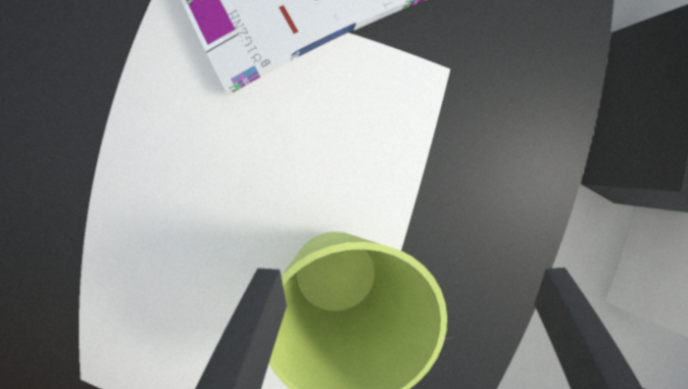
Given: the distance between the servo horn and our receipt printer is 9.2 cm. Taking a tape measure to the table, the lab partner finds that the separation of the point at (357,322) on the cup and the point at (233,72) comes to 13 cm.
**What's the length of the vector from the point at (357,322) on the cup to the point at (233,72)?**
Measured in 3D, the distance from the point at (357,322) on the cup to the point at (233,72) is 13 cm.

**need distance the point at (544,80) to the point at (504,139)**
A string stretched from the point at (544,80) to the point at (504,139) would measure 4.9 cm.

